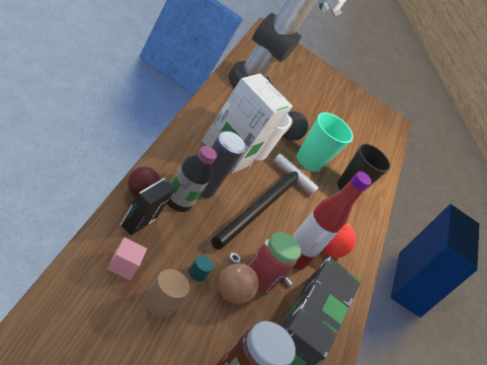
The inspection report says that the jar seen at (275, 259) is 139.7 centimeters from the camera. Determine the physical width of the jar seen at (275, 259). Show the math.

Depth ≈ 139.7 cm (given)
Edges: (258, 248), (286, 273)
Size in pixels = √((286 - 258)² + (273 - 248)²) = 38 px
Focal length ≈ 680 px
Real size = depth · size in pixels / focal length = 139.7 · 38 / 680 = 7.8 cm
